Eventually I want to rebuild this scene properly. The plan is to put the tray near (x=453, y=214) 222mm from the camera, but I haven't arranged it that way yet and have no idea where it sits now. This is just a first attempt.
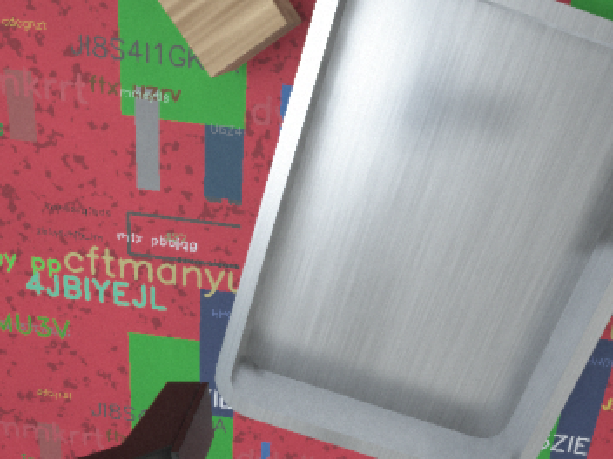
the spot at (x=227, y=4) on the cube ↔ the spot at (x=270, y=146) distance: 71mm
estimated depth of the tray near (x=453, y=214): 307mm
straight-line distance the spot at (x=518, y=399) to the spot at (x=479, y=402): 19mm
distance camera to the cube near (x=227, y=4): 262mm
